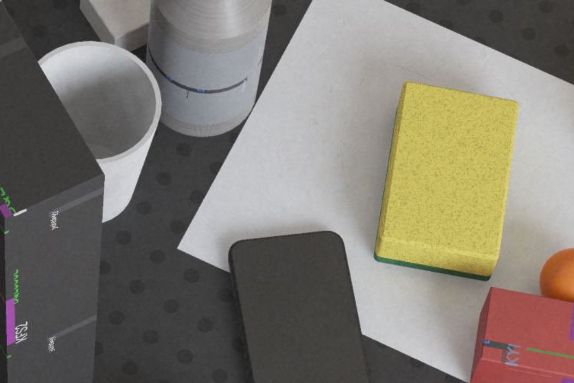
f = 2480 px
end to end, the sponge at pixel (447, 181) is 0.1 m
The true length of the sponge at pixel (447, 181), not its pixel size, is 0.1 m.
